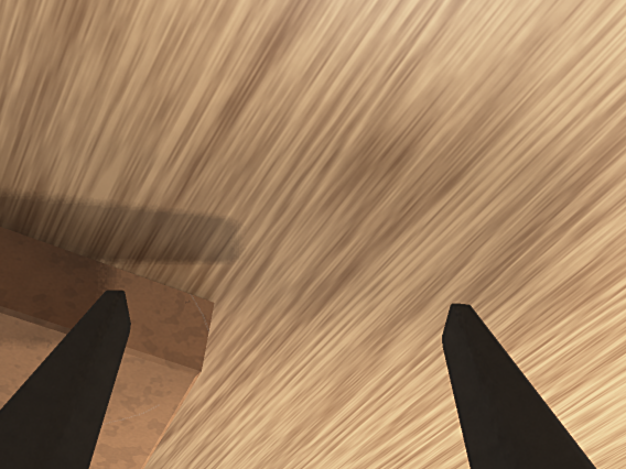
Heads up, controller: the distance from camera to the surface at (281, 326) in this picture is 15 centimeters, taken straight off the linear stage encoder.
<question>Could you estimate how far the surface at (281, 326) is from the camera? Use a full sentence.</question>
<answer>Seen from the camera, the surface at (281, 326) lies at a depth of 15 centimeters.</answer>
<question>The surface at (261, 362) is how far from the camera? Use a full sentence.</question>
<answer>The surface at (261, 362) has a depth from the camera of 15.9 centimeters.</answer>
